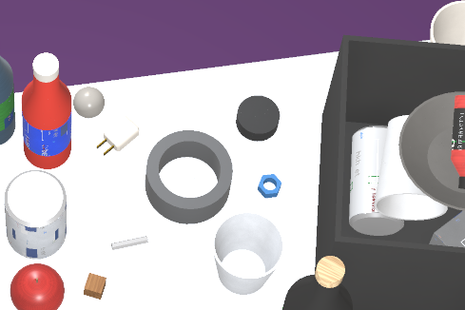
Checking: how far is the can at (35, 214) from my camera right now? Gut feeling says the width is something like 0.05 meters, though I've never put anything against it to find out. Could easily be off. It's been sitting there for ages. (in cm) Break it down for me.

Actual size ≈ 7.2 cm
Edge pixels: (5, 214), (66, 214)
Apparent size = 66 - 5 = 61 px
Focal length ≈ 2020 px
Distance = focal length · actual size / apparent size = 2020 · 7.2 / 61 = 238.4 cm
